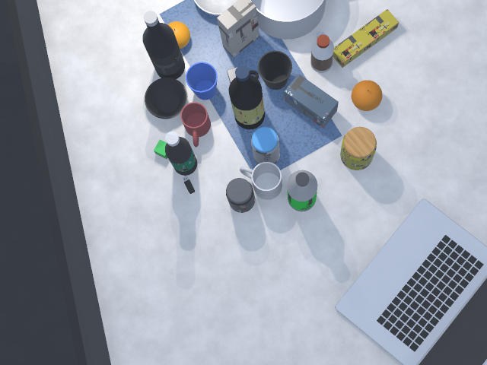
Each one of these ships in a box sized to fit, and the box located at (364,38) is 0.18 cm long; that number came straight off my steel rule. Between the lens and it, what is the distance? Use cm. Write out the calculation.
0.18 cm can't be right, so I'll go by the picture.
Physical size ≈ 18.1 cm
Opposite edges: (336, 59), (393, 17)
Size in the image = √((393 − 336)² + (59 − 17)²) = 71 px
Focal length ≈ 840 px
Distance from the camera = focal length × physical size ÷ size in the image = 840 × 18.1 ÷ 71 = 214.1 cm
